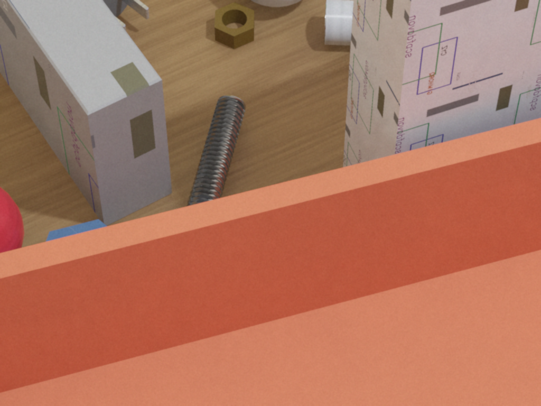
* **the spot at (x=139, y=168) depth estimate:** 0.6 meters.
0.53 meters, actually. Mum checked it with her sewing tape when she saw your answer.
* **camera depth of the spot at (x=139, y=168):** 0.53 meters.
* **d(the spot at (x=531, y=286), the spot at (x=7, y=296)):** 0.173 meters.
